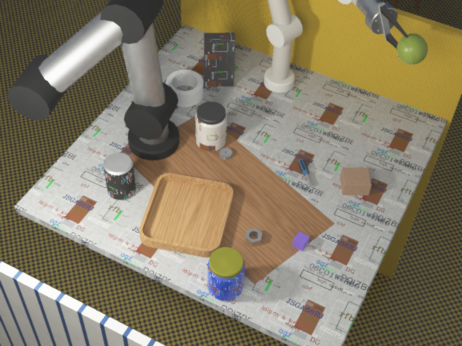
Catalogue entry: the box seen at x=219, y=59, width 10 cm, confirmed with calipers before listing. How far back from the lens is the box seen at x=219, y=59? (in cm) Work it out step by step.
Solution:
True span = 10.0 cm (your figure)
Edge pixels: (204, 59), (234, 59)
Span in pixels = 234 - 204 = 30 px
Focal length ≈ 710 px
Distance = focal length · true span / span in pixels = 710 · 10.0 / 30 = 236.7 cm
